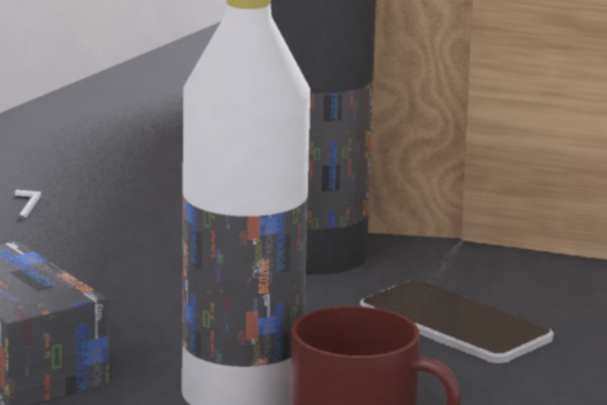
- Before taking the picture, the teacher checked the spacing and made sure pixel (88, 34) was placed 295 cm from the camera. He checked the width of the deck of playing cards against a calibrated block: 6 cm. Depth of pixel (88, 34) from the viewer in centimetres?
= 295
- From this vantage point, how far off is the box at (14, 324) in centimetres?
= 212
